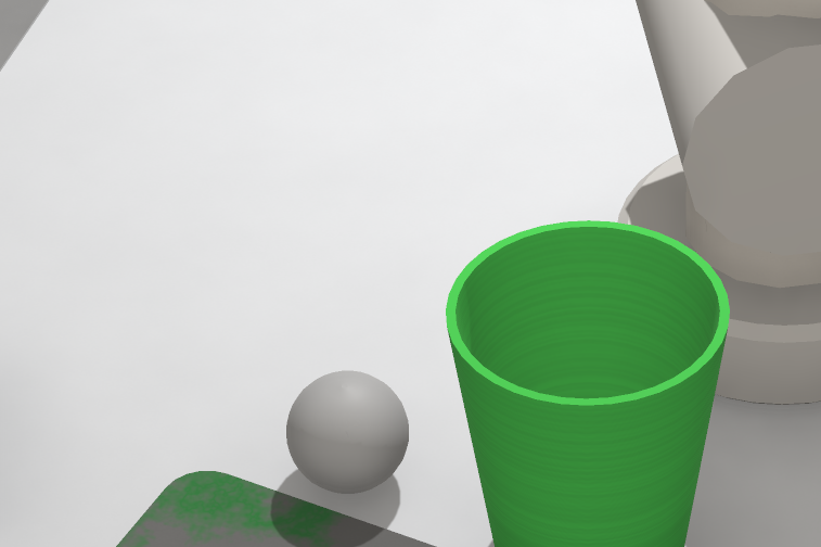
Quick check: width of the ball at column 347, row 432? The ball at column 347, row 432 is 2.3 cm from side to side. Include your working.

Actual span: about 2.3 cm (from the question)
Answer: 2.3 cm
